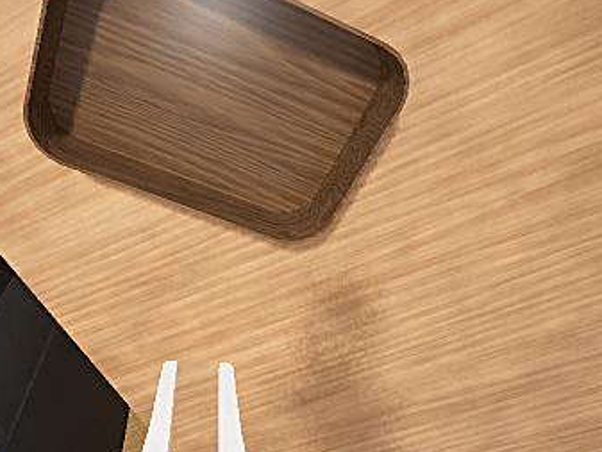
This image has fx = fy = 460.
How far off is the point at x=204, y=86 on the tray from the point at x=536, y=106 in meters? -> roughly 0.24 m
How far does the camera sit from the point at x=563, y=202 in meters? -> It's about 0.428 m away.
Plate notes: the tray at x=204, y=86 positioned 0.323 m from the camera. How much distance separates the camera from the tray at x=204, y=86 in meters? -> Using the given value, 0.323 m.
